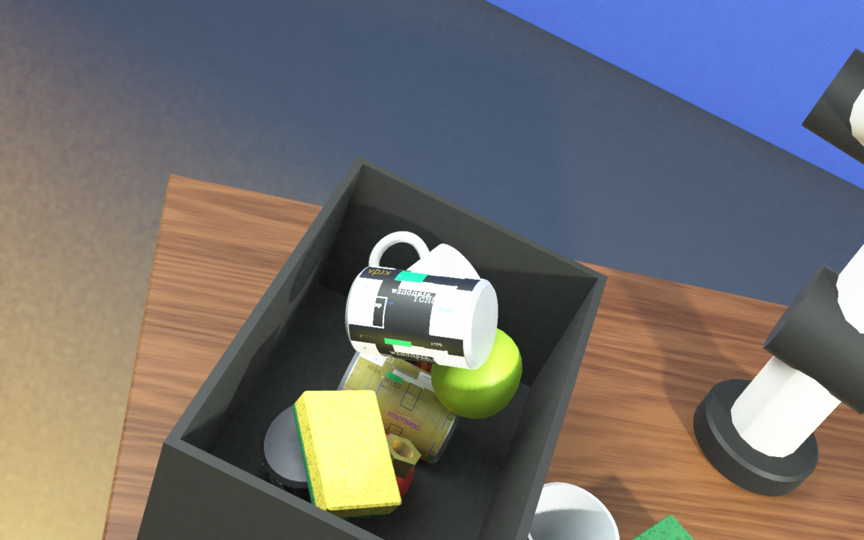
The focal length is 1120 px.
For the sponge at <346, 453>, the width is 6.9 cm.
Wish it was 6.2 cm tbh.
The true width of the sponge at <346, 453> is 6.9 cm.
